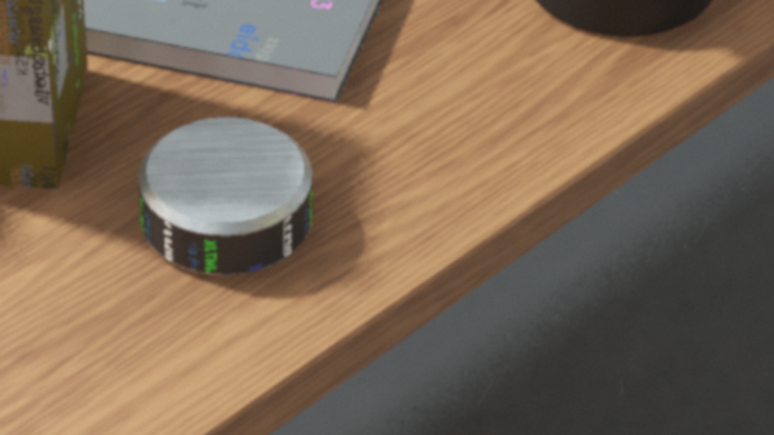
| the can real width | 8.3 cm |
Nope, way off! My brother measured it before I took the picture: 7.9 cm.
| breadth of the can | 7.9 cm |
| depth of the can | 111.6 cm |
